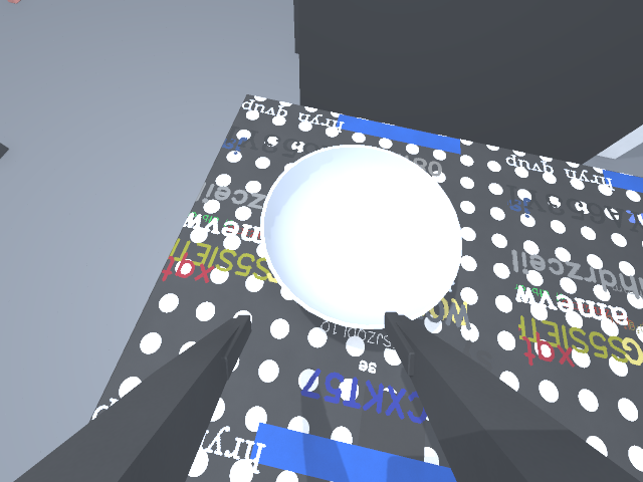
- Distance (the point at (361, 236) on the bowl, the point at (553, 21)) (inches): 22.5
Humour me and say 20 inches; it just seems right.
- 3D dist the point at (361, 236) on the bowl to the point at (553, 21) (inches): 22.5
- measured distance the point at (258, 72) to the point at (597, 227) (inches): 66.1
